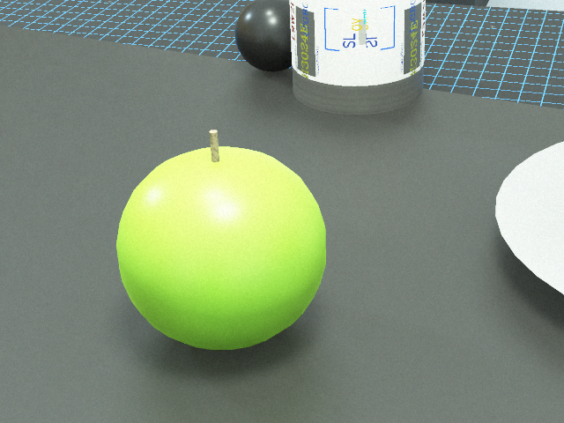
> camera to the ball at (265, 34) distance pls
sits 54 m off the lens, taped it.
54 m can't be right. It looks like about 53.9 cm.
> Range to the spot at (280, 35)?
54 cm.
